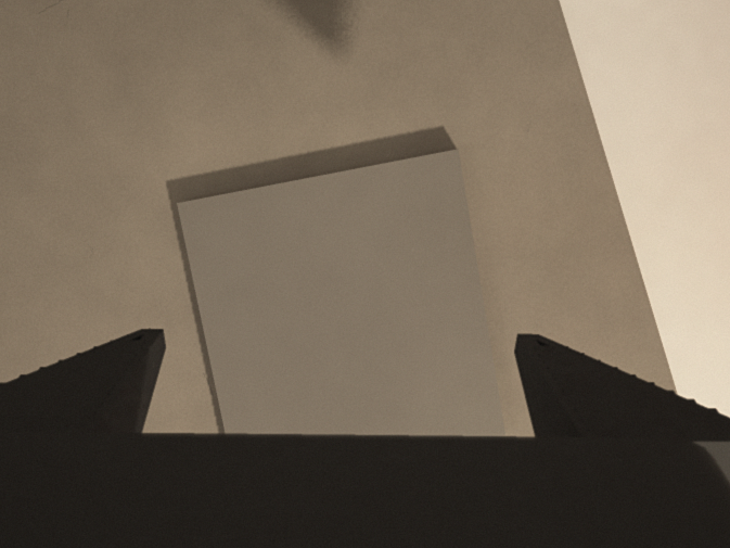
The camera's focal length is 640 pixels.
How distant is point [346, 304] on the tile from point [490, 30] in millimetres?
The straight-line distance between point [346, 304] on the tile and point [490, 30] is 92 mm.
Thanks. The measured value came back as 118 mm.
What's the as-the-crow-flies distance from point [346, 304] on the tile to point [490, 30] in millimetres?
The Euclidean distance from point [346, 304] on the tile to point [490, 30] measures 118 mm.
